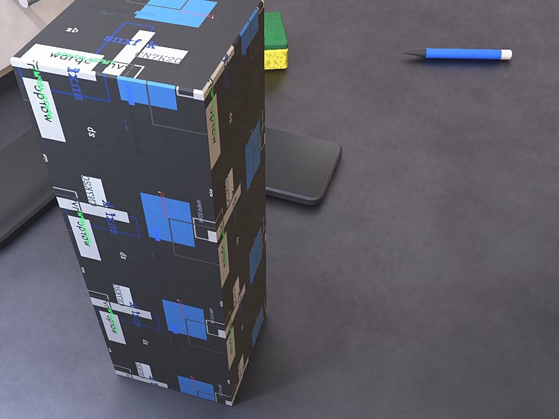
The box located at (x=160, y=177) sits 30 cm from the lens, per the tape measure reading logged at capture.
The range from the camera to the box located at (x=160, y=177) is 30 cm.
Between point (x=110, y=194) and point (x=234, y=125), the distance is 7.3 cm.
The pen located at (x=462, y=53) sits 77 cm from the camera.
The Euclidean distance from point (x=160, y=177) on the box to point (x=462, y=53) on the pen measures 57.7 cm.
